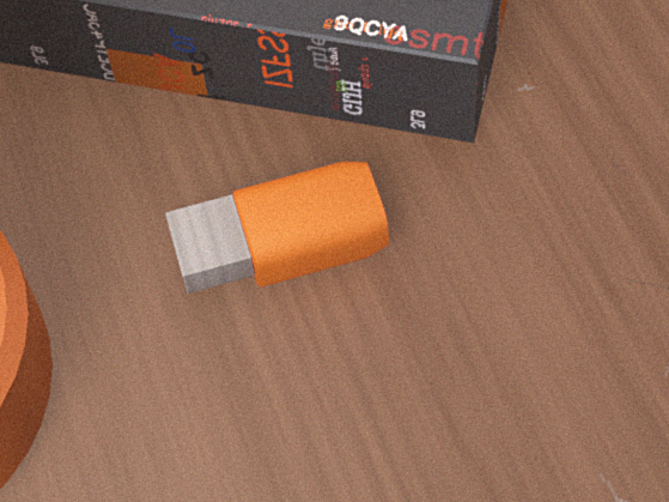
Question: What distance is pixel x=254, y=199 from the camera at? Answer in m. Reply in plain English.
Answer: It's about 0.382 m away.

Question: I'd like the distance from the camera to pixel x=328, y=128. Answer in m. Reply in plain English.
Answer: I'd estimate 0.413 m.

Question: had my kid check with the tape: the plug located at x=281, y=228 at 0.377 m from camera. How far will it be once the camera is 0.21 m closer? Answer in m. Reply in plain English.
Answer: That would be 0.167 m.

